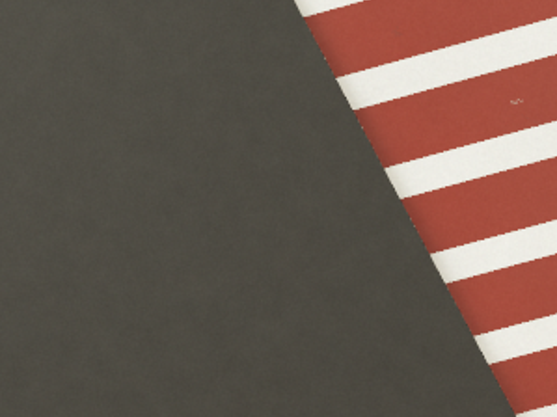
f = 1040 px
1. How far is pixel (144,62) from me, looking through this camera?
That's 8.8 inches.
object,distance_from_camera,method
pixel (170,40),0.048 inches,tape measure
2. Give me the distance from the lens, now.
About 8.7 inches, going by the photo. Is 0.048 inches a typo?
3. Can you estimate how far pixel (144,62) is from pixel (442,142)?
Somewhere around 2.7 inches.
